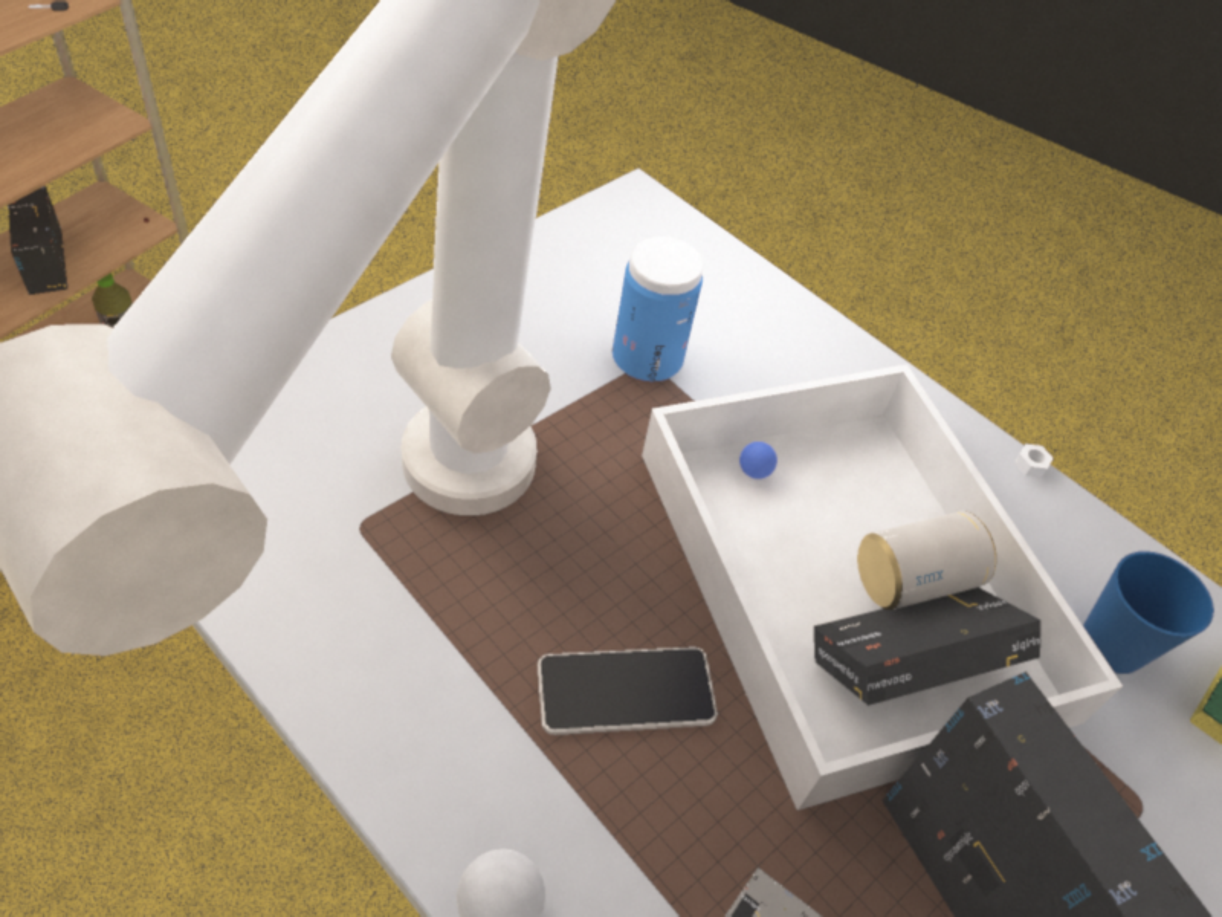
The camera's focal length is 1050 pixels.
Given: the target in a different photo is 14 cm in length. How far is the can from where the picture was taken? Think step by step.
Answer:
Physical size ≈ 7.2 cm
Opposite edges: (917, 521), (936, 597)
Apparent size = √((936 - 917)² + (597 - 521)²) = 78 px
Distance = focal length · physical size / apparent size = 1050 · 7.2 / 78 = 96.9 cm
